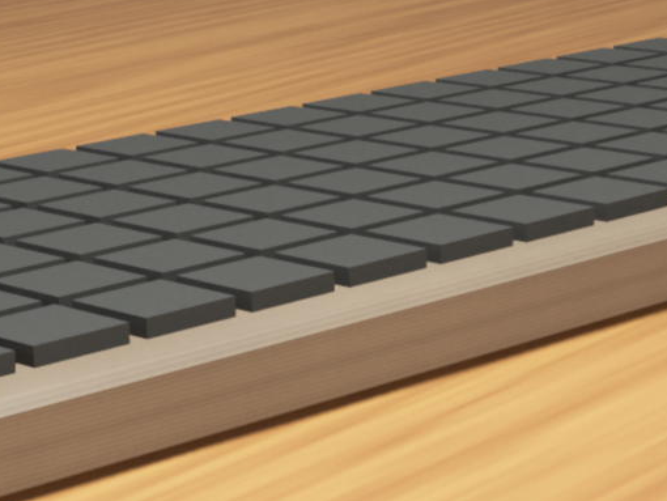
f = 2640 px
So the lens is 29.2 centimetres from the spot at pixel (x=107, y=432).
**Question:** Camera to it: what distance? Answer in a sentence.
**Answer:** Measured from the camera, the spot at pixel (x=107, y=432) is 29.2 centimetres away.

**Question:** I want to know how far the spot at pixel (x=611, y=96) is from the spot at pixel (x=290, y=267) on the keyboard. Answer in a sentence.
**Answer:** The spot at pixel (x=290, y=267) on the keyboard and the spot at pixel (x=611, y=96) are 13.3 centimetres apart.

